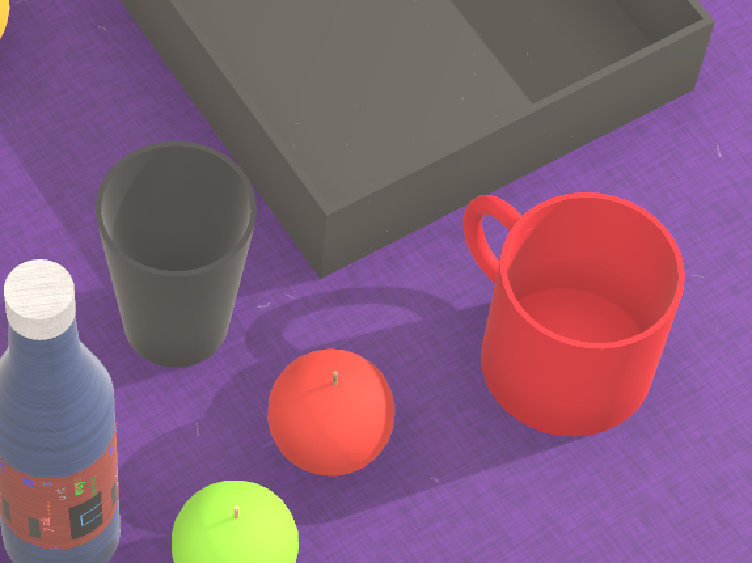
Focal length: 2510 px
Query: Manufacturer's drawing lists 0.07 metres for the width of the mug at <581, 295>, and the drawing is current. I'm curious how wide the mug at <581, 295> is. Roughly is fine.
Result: 0.07 metres
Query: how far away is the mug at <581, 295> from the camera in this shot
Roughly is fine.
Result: approx. 0.96 metres
